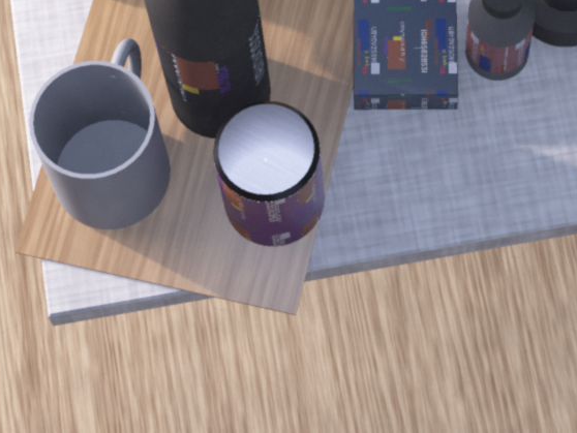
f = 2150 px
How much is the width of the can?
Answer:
Approx. 0.07 m.
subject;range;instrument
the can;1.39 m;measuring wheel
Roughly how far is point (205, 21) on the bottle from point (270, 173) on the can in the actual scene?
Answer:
Approx. 0.12 m.
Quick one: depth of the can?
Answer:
1.39 m.
